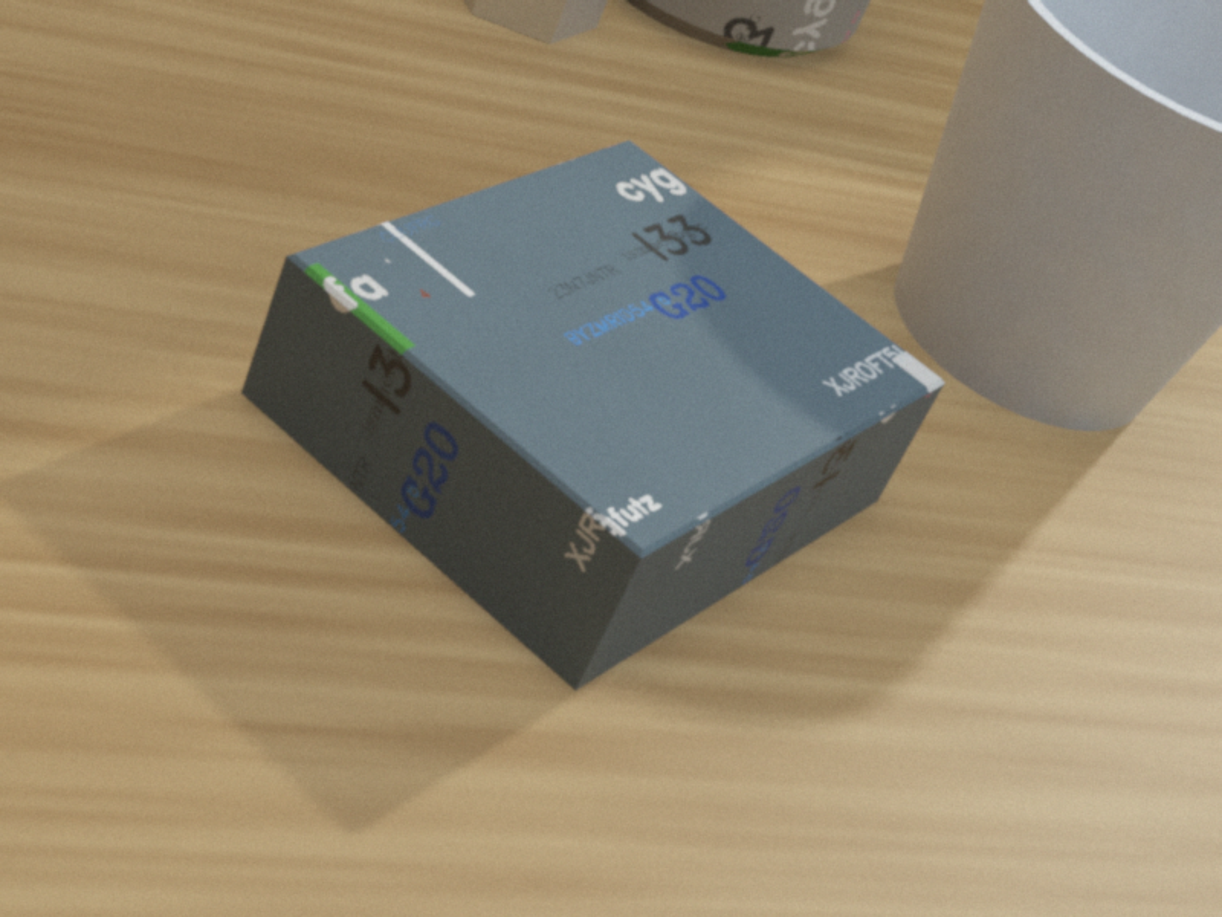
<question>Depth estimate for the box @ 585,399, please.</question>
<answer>It's roughly 344 millimeters from the lens.</answer>
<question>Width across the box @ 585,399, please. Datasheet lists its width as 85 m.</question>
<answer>About 85 millimeters, going by the photo. Is 85 m a typo?</answer>
